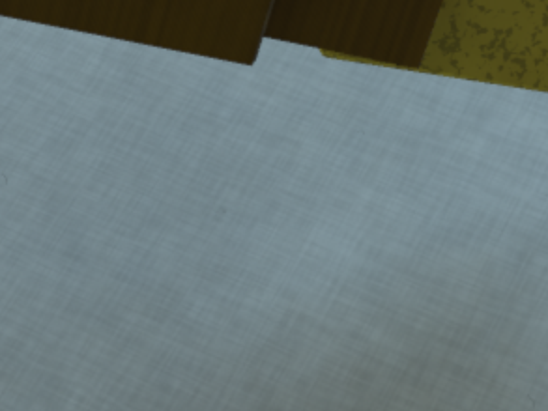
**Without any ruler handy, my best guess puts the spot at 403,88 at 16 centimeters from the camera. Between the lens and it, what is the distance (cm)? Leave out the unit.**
60.4

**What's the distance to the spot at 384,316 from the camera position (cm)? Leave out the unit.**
56.2

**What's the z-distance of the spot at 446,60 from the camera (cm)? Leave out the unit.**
46.5

